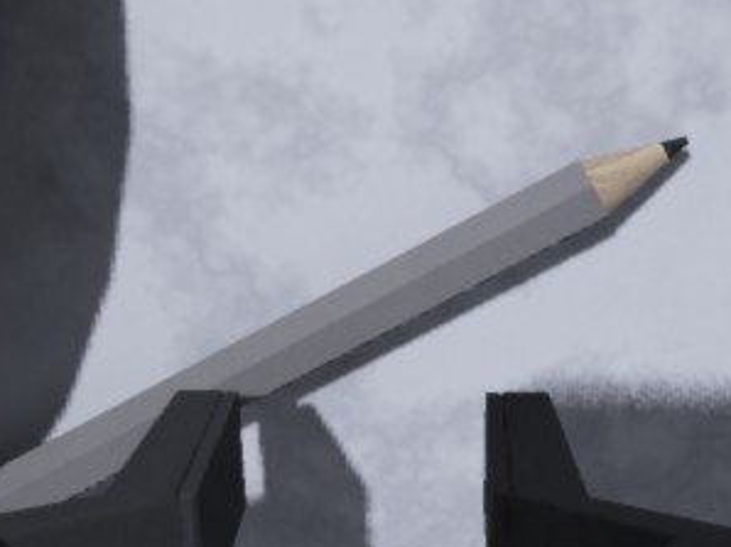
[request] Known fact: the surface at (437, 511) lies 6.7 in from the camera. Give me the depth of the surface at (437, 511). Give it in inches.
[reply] 6.7 in
